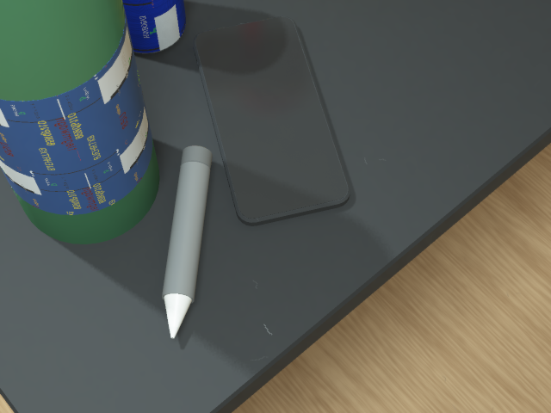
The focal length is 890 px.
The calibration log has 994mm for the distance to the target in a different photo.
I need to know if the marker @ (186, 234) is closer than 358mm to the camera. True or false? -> False.
